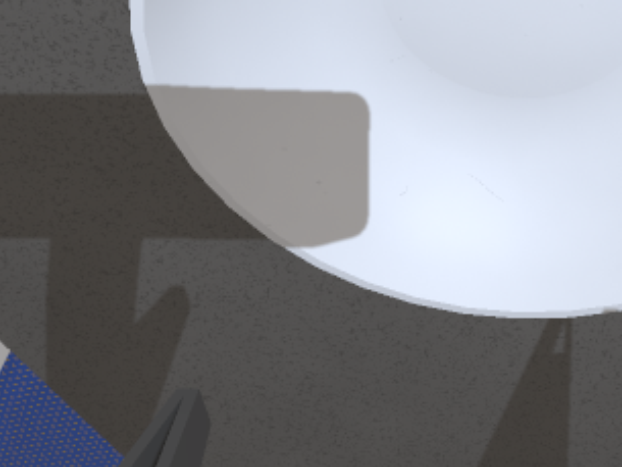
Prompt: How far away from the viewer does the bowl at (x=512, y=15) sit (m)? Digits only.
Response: 0.265

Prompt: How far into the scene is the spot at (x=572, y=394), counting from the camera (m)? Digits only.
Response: 0.394

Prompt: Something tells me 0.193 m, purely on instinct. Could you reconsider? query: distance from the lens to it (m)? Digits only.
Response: 0.394

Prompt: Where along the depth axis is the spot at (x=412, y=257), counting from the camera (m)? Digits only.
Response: 0.3

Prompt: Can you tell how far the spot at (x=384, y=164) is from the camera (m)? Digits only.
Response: 0.298

